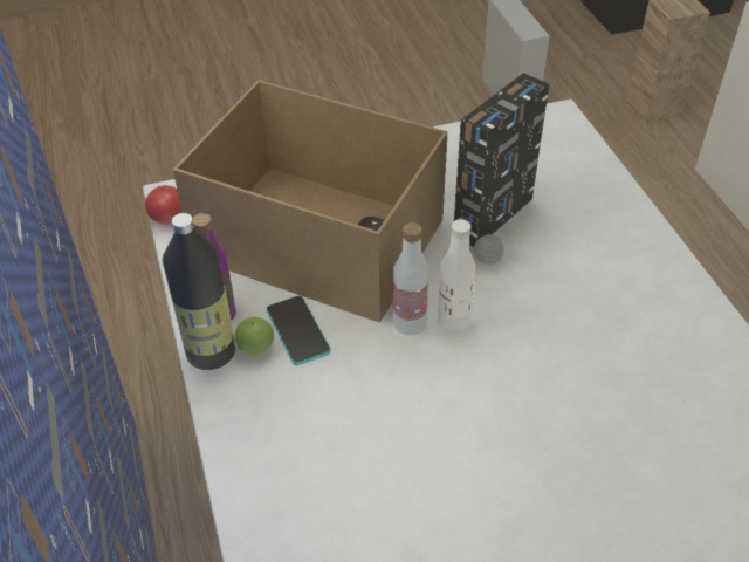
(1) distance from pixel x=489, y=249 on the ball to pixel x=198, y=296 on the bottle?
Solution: 0.56 m.
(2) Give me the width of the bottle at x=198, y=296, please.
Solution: 0.09 m.
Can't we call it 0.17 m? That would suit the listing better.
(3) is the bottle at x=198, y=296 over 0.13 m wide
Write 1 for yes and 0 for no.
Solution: 0
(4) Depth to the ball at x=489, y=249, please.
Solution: 1.73 m.
